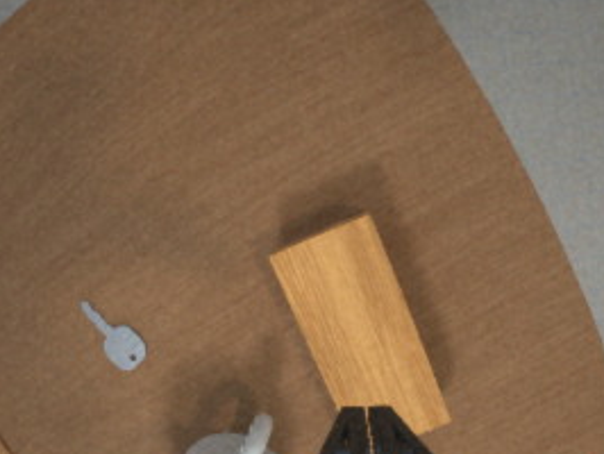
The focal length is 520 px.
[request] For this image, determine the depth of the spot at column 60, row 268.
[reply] 295 millimeters.
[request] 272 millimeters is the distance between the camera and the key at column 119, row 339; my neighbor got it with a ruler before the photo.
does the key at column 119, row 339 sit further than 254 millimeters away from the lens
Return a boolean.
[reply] True
